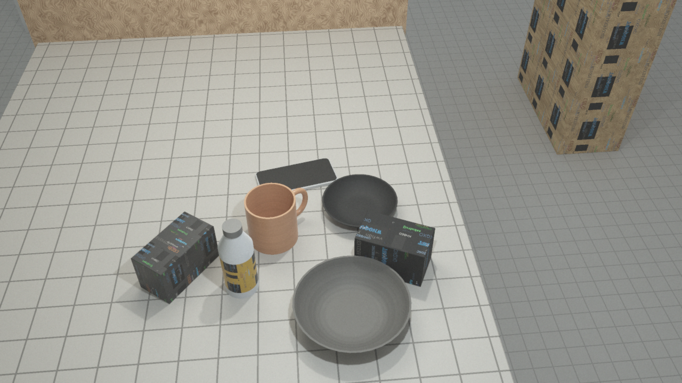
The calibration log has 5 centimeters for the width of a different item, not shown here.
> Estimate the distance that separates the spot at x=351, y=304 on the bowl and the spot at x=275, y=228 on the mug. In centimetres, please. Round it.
18 centimeters
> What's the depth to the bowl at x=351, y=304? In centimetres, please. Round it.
103 centimeters
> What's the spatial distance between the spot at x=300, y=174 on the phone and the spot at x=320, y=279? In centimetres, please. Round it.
28 centimeters
